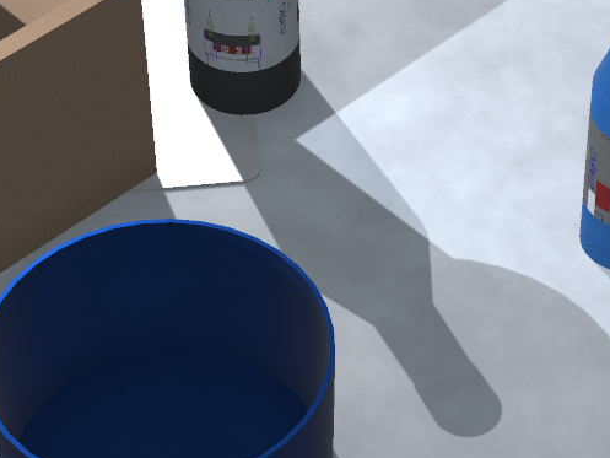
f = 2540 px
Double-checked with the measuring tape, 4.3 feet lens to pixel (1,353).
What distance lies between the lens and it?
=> 4.3 feet
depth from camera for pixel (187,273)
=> 4.5 feet
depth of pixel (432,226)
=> 4.8 feet
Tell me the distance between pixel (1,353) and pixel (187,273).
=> 0.4 feet
